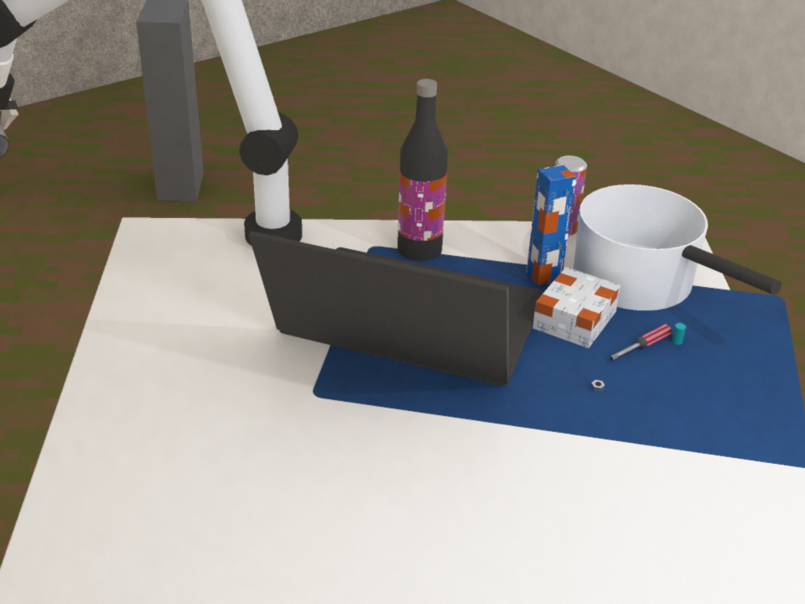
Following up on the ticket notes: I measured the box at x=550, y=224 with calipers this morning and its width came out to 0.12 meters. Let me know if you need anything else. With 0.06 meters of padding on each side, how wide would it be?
0.24 meters
